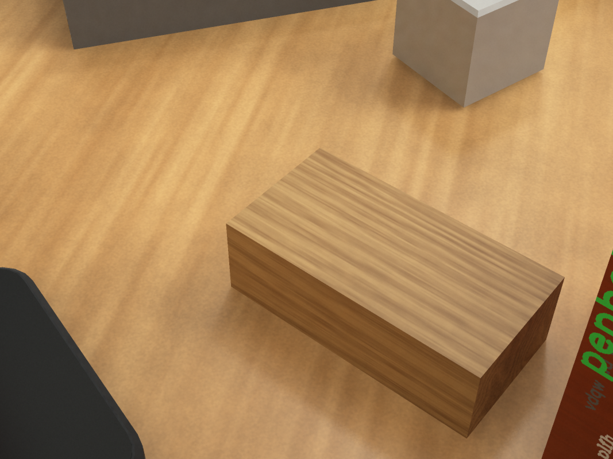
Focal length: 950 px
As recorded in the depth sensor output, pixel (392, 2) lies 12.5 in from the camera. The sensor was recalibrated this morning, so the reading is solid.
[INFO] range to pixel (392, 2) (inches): 12.5
